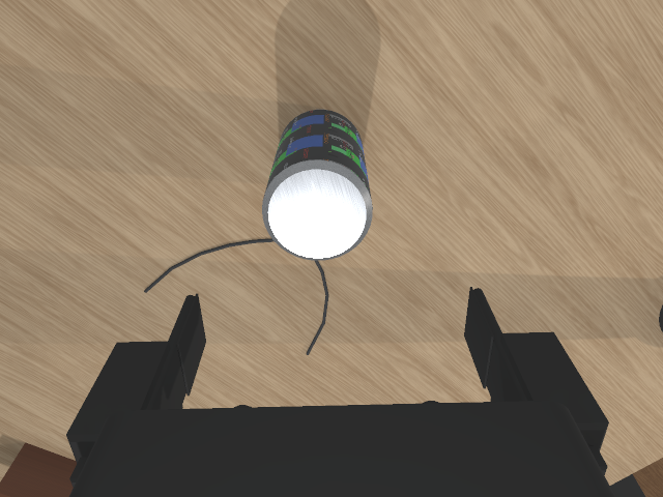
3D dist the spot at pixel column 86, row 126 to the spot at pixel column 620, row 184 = 43 centimeters.
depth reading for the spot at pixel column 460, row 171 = 42.5 centimeters.
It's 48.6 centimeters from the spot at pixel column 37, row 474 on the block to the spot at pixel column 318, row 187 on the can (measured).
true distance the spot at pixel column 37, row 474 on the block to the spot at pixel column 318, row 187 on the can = 48.6 centimeters.
